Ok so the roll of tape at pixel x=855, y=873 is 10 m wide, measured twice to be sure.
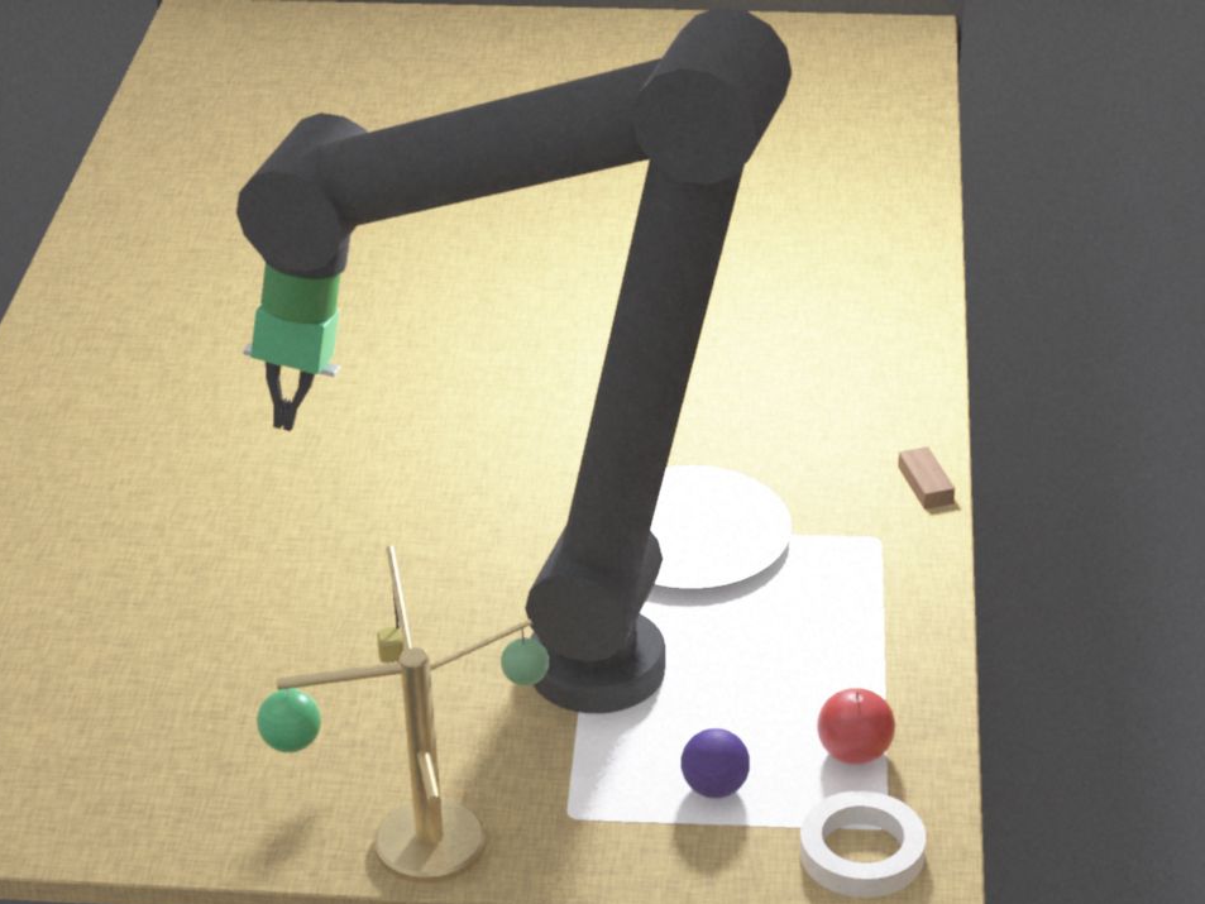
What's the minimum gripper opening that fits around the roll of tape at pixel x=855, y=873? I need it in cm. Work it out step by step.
10 m can't be right, so I'll go by the picture.
Depth: about 235.4 cm
Opposite edges: (801, 844), (924, 844)
Apparent size = 924 - 801 = 123 px
Focal length: about 2580 px
Actual size = depth * apparent size / focal length = 235.4 * 123 / 2580 = 11.2 cm
